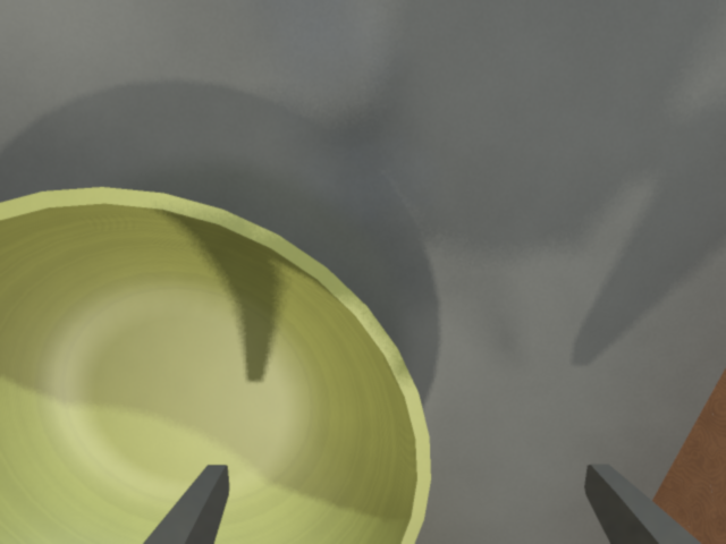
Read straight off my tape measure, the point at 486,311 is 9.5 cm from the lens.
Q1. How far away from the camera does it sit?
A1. 9.5 cm

